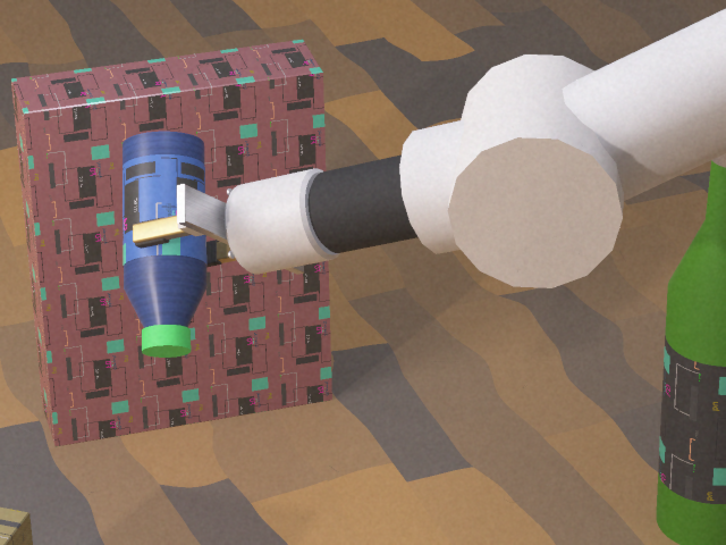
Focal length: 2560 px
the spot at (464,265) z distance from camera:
2.1 m
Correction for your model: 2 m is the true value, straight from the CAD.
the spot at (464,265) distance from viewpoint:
2 m
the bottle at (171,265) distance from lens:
1.5 m
